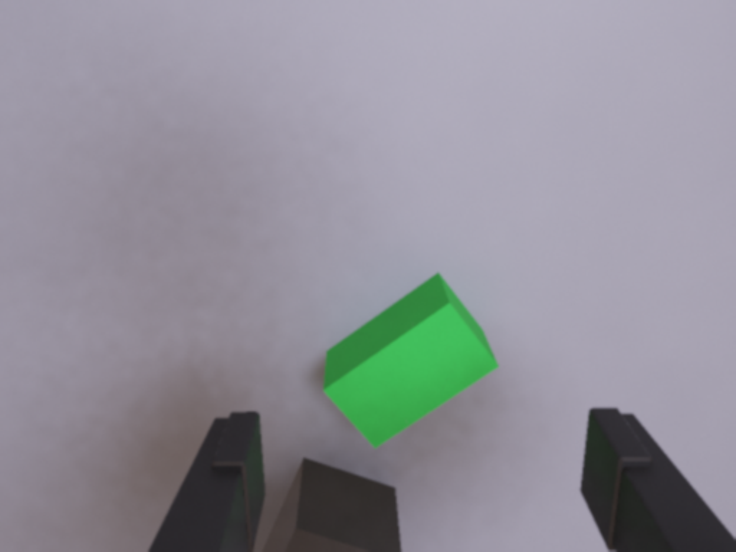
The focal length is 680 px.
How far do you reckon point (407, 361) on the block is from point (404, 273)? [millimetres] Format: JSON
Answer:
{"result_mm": 28}
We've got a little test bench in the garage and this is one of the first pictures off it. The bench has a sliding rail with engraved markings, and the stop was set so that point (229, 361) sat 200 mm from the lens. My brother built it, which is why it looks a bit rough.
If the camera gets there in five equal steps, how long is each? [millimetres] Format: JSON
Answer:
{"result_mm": 40}
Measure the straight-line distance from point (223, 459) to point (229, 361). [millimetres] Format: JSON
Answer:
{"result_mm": 90}
